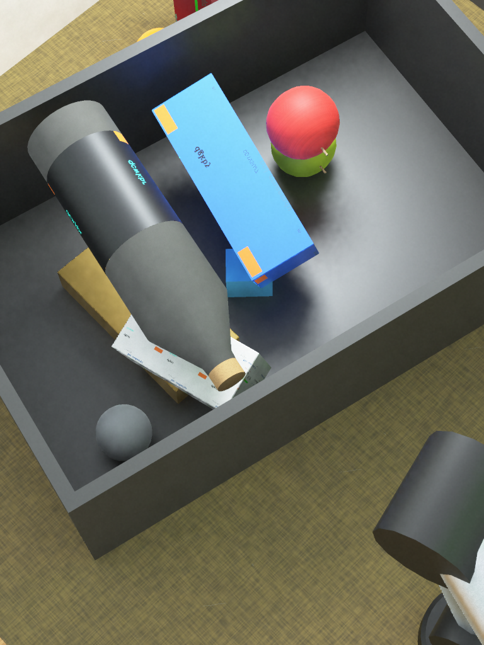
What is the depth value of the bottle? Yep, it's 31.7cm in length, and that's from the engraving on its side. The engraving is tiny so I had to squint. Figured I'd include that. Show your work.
Real span = 31.7 cm (from the question)
Edges: (52, 112), (234, 385)
Span in pixels = √((234 - 52)² + (385 - 112)²) = 328 px
Focal length ≈ 1210 px
Distance from the camera = focal length · real span / span in pixels = 1210 · 31.7 / 328 = 116.9 cm
